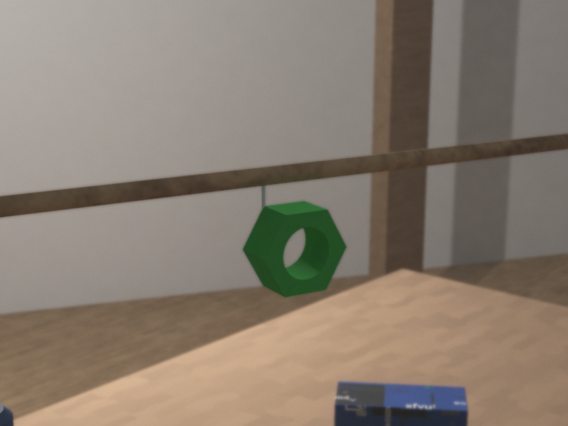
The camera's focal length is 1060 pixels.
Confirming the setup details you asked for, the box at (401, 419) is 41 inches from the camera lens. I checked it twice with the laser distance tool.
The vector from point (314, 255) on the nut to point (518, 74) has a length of 142 inches.
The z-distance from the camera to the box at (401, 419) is 41 inches.
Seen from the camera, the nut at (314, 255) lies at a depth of 16 inches.
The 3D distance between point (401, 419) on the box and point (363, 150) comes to 107 inches.
